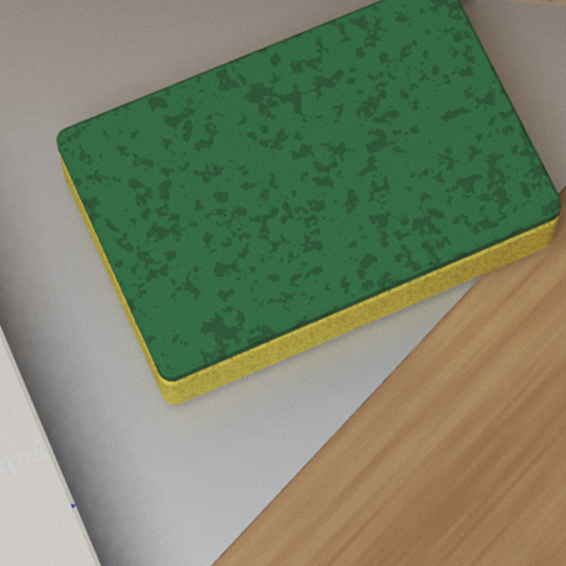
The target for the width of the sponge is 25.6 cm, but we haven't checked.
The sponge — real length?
The overall length of the sponge works out to 10.8 cm.
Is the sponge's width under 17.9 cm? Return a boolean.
true
